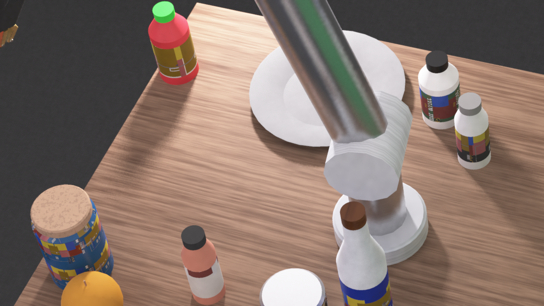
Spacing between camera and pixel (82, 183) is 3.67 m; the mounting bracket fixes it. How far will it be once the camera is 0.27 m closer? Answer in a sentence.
It works out to 3.4 m.
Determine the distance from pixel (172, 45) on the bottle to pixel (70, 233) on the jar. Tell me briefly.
Straight line: 0.38 m.
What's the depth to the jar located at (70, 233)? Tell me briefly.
2.21 m from the camera.
